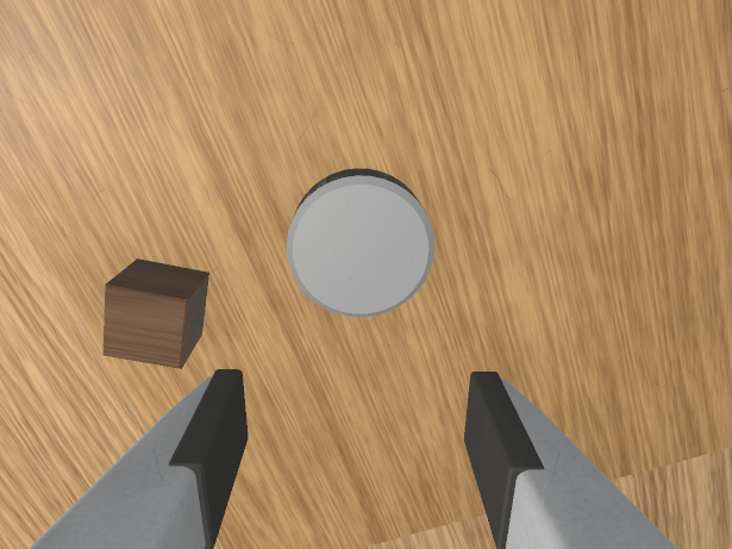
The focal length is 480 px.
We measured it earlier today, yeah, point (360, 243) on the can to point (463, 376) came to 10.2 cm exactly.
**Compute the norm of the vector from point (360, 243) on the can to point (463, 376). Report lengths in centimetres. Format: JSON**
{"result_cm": 10.2}

